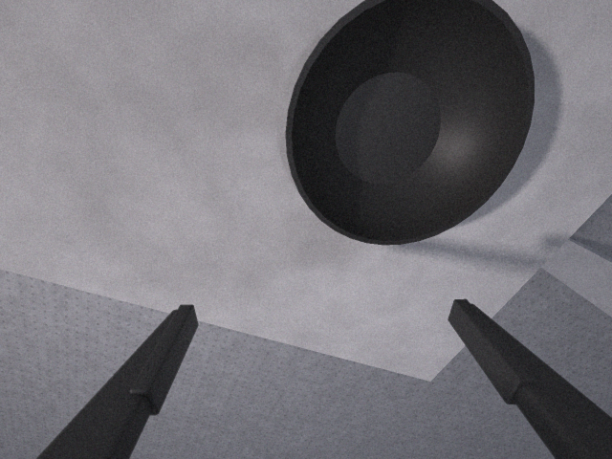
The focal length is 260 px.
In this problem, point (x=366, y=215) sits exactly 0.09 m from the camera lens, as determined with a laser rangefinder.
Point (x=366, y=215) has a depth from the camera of 0.09 m.
